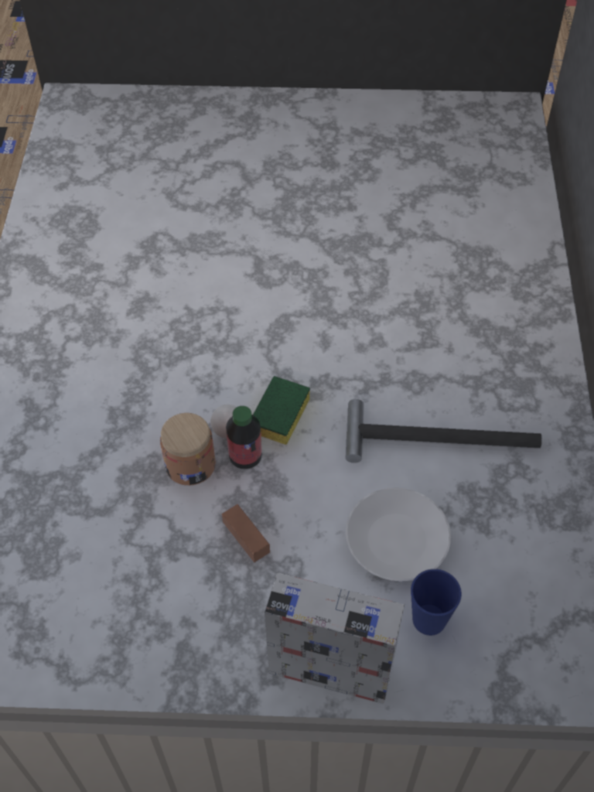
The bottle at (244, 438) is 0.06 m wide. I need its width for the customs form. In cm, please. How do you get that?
Real size = 6.0 cm (given)
Answer: 6.0 cm
